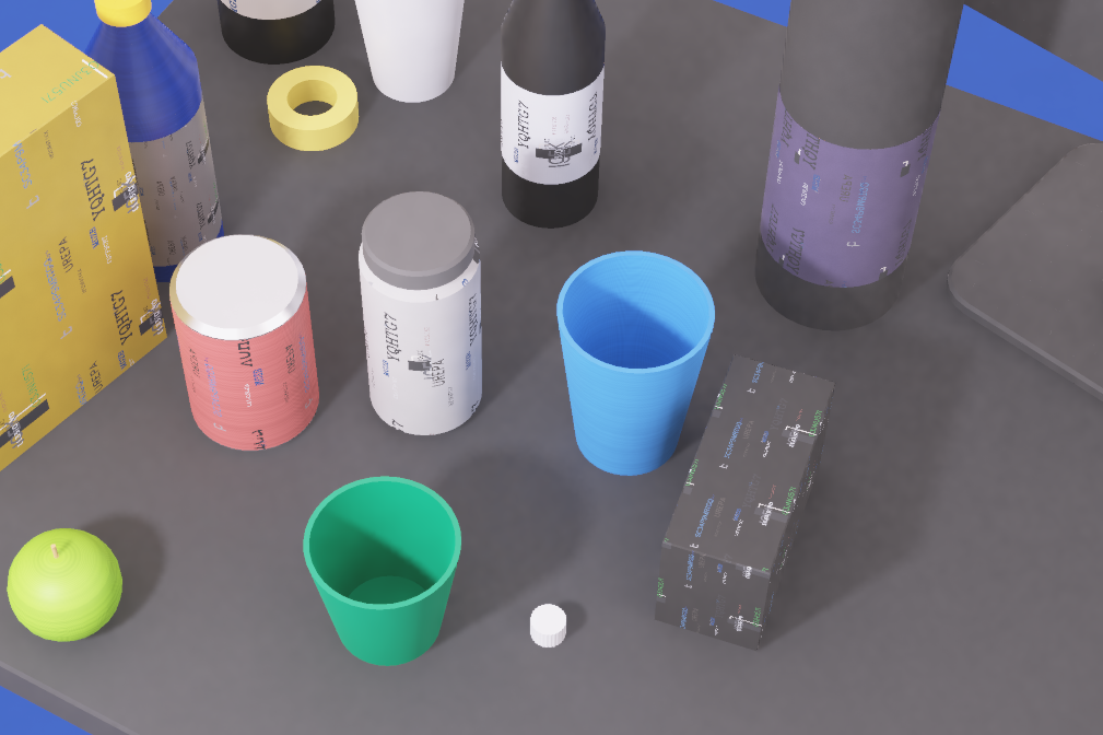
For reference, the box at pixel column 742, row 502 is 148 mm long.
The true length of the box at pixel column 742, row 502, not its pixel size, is 148 mm.
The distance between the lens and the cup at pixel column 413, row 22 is 1338 mm.
